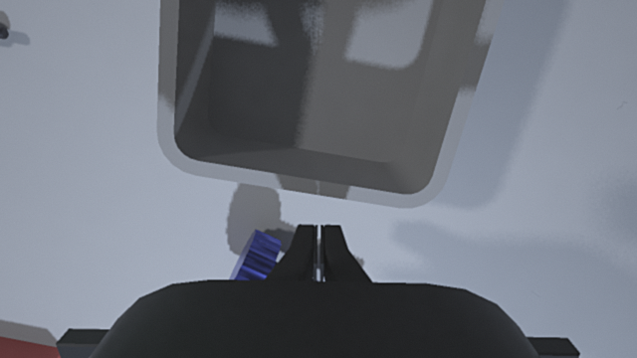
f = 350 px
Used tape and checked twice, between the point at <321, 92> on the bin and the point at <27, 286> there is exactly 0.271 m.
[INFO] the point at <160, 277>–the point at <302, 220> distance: 0.12 m.
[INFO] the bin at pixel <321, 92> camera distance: 0.22 m.
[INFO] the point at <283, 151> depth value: 0.217 m.
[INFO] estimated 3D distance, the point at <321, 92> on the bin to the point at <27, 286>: 0.271 m.
